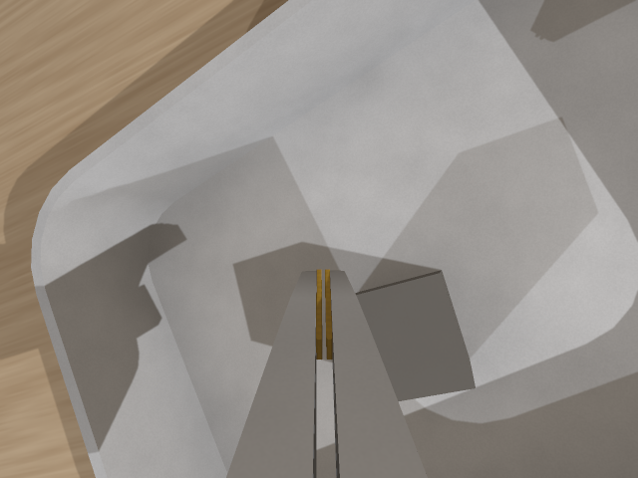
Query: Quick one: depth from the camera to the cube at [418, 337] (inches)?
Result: Estimated at 5.2 in.
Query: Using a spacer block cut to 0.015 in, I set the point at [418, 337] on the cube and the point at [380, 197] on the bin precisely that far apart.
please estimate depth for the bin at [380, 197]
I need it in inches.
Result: 7 in or so.
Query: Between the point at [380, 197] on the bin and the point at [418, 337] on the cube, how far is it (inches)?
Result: It looks closer to 2.8 in, so I'd double-check that 0.015 in.
